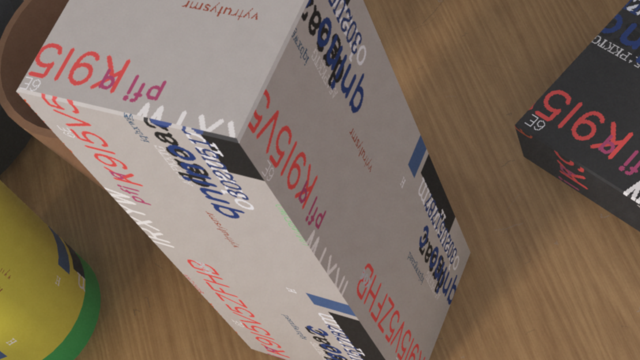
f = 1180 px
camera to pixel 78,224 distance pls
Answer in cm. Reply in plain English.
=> Roughly 54.1 centimetres from the viewpoint.
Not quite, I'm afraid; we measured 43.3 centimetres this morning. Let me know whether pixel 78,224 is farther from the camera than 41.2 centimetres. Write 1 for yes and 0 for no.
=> 1
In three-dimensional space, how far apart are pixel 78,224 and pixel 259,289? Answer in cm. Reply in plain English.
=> It comes to 13.4 centimetres.
